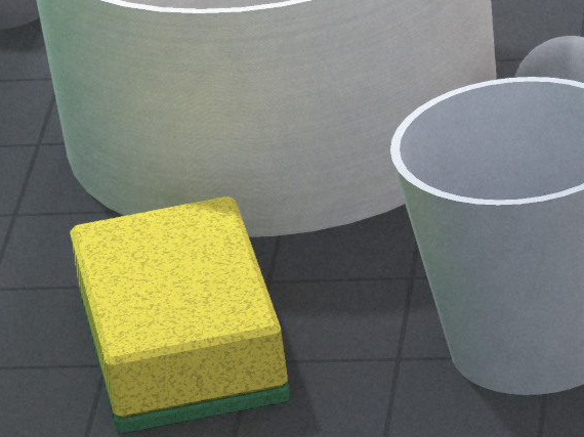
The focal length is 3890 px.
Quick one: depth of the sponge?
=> Roughly 1.32 m.
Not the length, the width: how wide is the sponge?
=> Roughly 0.06 m.
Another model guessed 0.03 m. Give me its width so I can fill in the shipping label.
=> Roughly 0.06 m.
